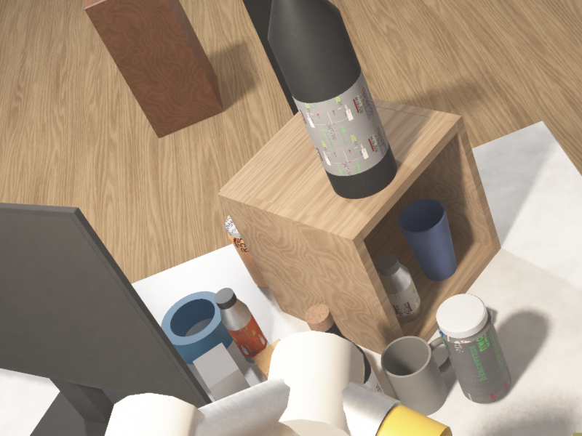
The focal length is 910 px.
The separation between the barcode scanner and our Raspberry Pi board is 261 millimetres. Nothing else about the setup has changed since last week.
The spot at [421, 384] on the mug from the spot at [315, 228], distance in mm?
roughly 237 millimetres
